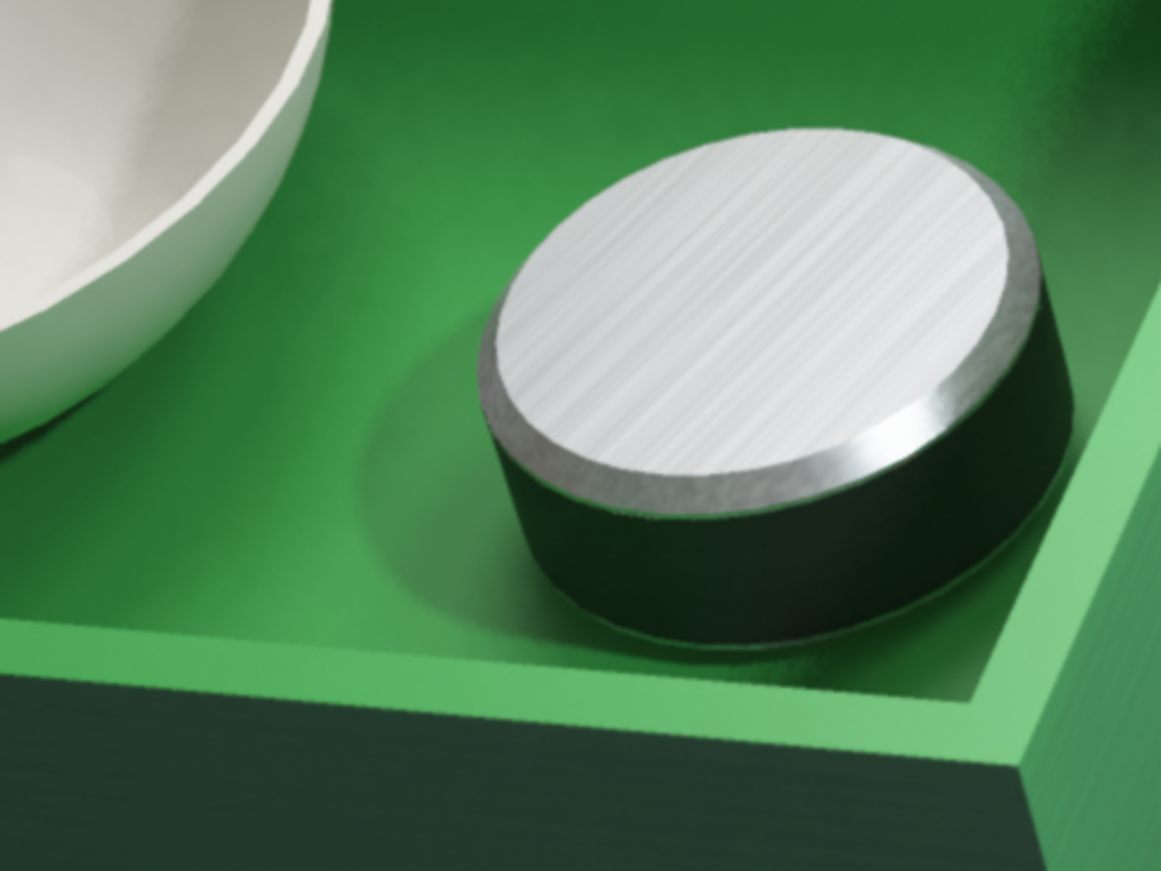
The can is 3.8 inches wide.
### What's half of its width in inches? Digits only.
1.9

